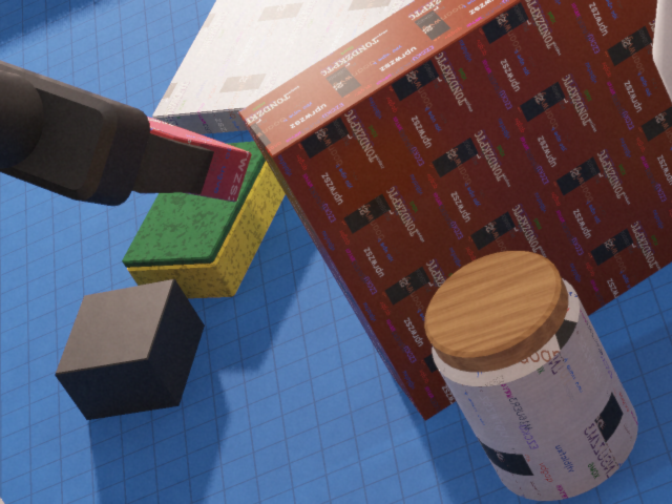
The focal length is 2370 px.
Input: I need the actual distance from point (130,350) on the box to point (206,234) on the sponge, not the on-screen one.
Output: 10.2 centimeters
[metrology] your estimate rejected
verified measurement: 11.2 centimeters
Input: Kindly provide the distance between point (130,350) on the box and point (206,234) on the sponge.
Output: 11.2 centimeters
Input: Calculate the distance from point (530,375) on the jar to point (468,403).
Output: 4.6 centimeters
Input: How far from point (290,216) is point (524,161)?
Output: 31.2 centimeters
